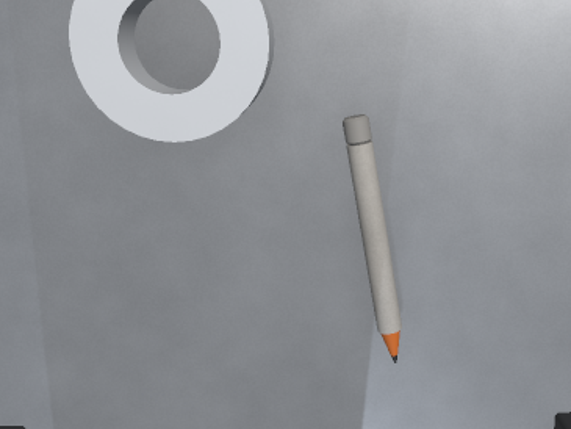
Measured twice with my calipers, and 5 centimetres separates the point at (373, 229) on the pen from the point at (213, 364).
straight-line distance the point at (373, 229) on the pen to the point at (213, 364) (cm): 5
